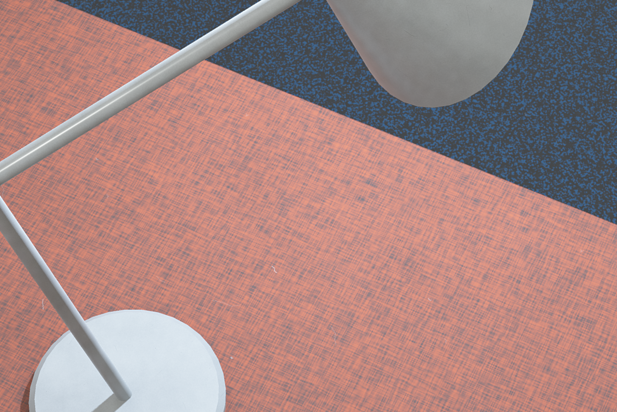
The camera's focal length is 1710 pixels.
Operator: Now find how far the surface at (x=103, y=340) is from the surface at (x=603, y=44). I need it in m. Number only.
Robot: 1.29
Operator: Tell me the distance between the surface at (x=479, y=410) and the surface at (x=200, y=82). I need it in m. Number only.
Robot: 0.38
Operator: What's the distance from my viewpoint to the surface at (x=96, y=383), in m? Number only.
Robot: 1.27
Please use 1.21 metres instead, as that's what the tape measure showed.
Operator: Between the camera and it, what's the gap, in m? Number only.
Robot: 1.21
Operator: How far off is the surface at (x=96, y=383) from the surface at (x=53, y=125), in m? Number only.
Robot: 0.24
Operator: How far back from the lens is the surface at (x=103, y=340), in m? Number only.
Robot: 1.23
